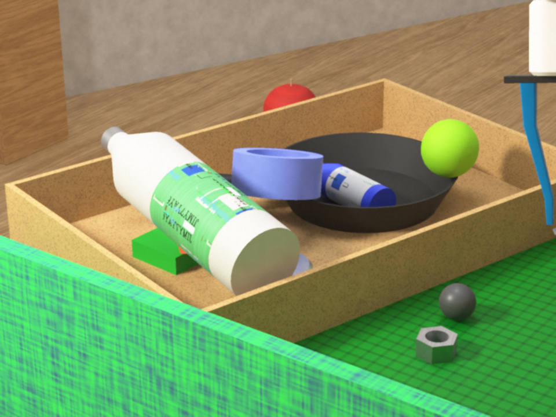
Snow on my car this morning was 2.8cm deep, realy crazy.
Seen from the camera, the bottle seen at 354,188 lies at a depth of 165cm.
